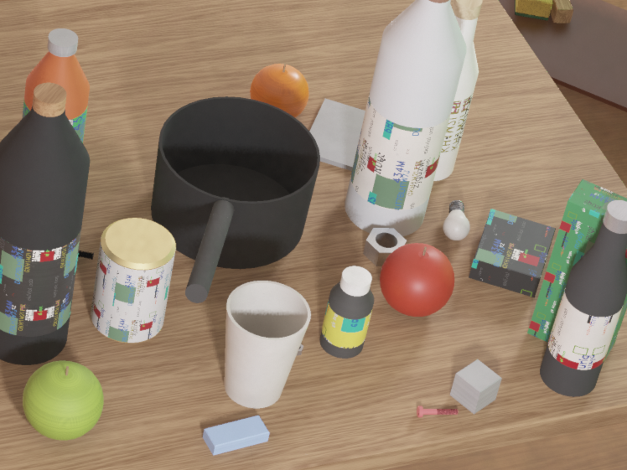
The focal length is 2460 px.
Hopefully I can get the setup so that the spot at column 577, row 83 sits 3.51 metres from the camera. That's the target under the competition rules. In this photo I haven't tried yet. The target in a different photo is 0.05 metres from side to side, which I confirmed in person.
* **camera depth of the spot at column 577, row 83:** 4.42 metres
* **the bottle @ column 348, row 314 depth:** 2.46 metres
